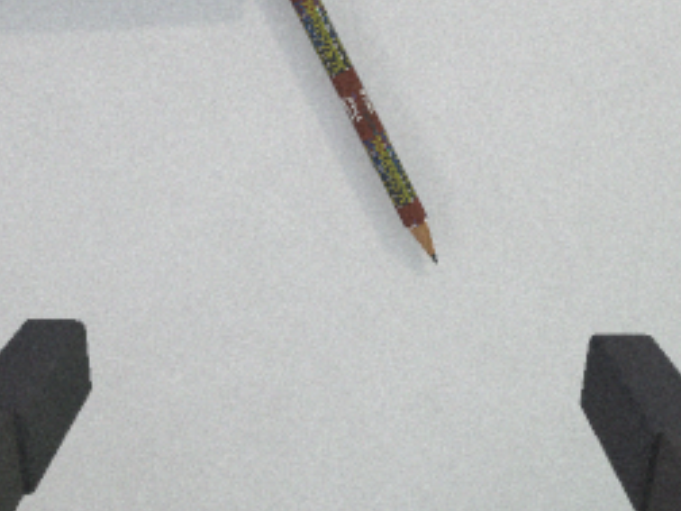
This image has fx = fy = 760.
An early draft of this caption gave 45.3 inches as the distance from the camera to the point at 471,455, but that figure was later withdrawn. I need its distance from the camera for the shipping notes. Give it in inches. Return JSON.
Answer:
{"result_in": 12.1}
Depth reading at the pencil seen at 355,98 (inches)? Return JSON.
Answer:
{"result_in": 9.8}
